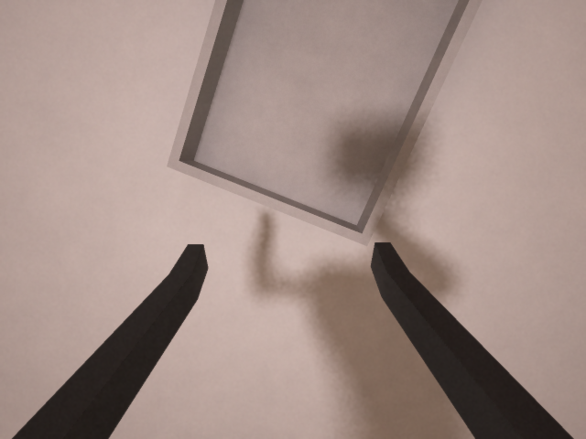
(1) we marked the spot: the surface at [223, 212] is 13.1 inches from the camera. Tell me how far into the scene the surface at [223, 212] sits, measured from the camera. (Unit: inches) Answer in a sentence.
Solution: The surface at [223, 212] is at a depth of 13.1 inches.
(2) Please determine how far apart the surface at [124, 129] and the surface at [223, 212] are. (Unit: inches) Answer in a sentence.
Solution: Between the surface at [124, 129] and the surface at [223, 212], the distance is 5.4 inches.
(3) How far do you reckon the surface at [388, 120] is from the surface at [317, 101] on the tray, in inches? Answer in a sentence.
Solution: The vector from the surface at [317, 101] on the tray to the surface at [388, 120] has a length of 2.9 inches.
